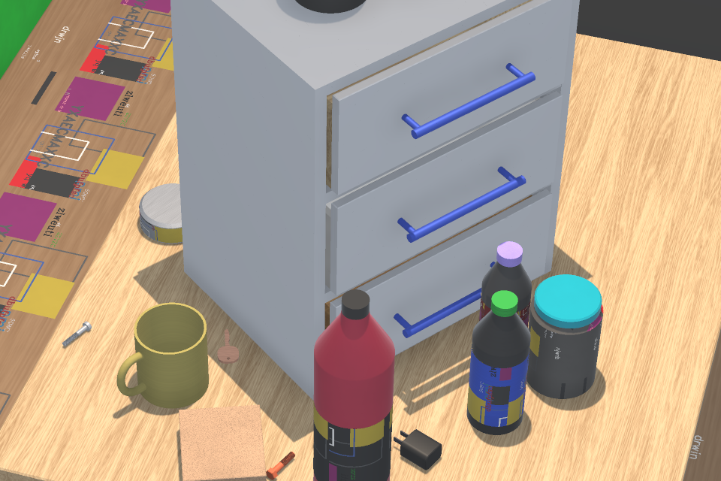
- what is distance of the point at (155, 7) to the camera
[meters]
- I'd estimate 4.29 m.
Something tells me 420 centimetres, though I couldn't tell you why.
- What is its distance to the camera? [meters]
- 4.29 m from the camera.
